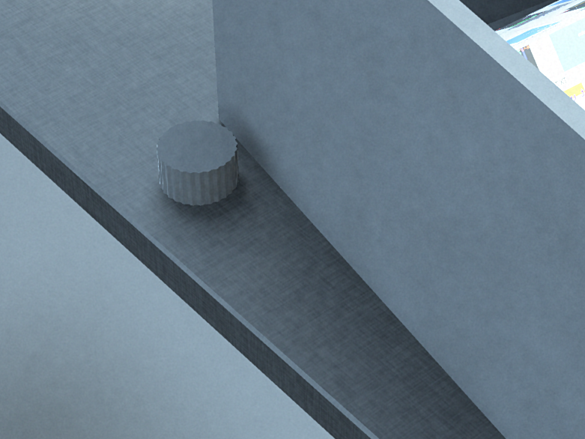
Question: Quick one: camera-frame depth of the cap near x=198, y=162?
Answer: 100.5 cm

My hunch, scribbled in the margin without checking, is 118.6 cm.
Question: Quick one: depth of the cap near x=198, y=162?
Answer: 100.5 cm

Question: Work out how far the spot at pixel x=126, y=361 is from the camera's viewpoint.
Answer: 183.6 cm

